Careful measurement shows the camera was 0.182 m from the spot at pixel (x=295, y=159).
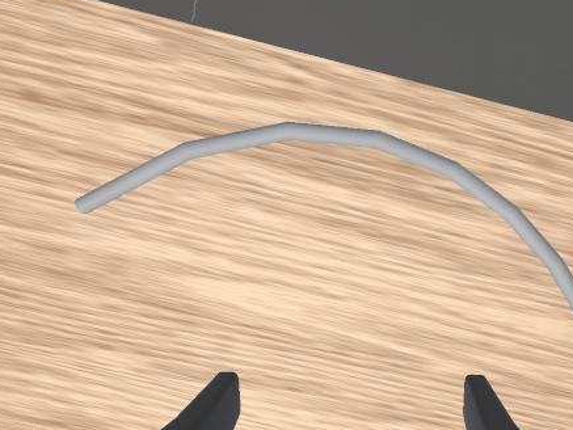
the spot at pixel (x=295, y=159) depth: 0.182 m
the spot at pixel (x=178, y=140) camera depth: 0.191 m
